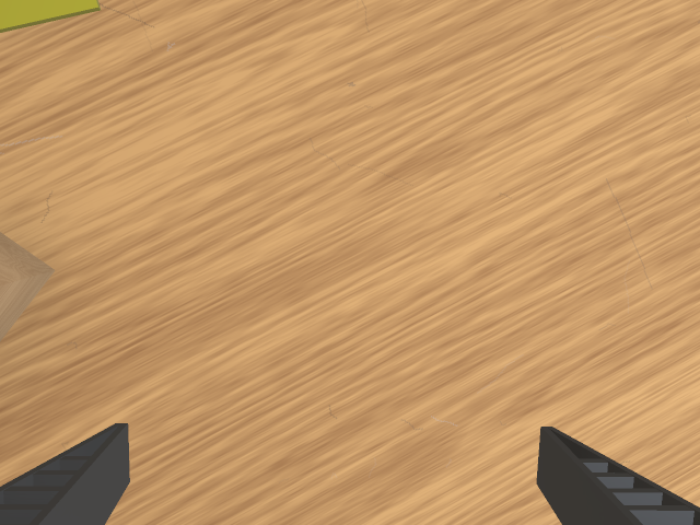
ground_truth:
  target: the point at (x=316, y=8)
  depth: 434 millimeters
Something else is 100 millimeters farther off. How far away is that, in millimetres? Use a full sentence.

Going by the figure you gave, it's 534 millimeters.

